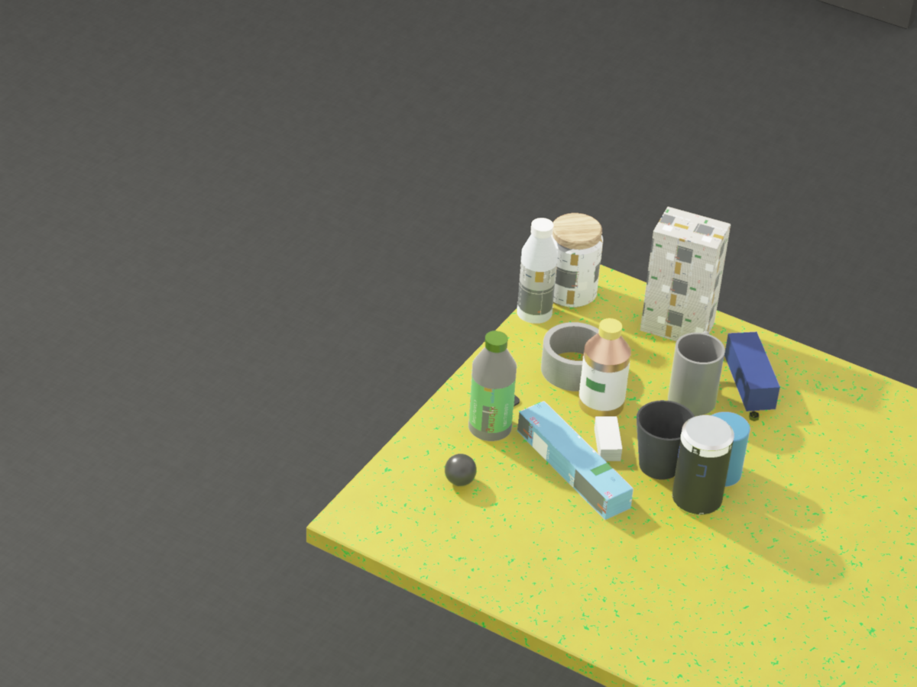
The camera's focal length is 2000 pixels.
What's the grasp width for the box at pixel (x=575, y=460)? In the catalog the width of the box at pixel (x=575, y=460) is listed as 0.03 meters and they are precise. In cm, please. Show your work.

Physical span ≈ 3.0 cm, as given
Answer: 3.0 cm
